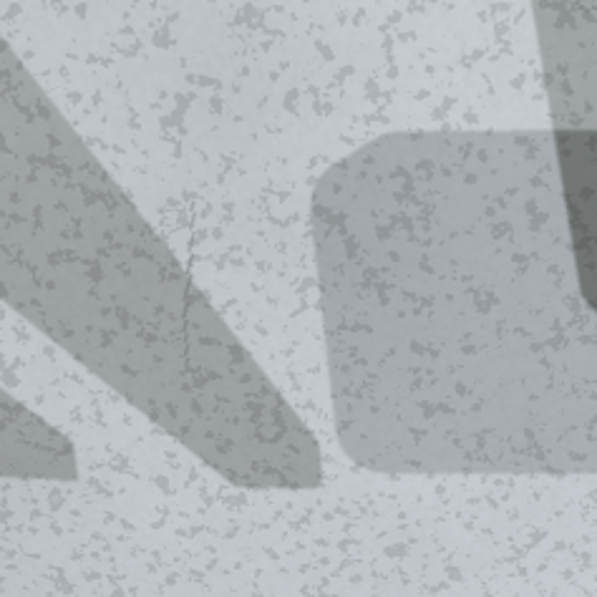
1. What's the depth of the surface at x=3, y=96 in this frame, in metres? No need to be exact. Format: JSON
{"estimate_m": 0.11}
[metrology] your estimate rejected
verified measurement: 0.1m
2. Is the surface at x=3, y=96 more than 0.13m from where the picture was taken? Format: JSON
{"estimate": false}
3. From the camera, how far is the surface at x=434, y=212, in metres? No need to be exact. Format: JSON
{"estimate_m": 0.1}
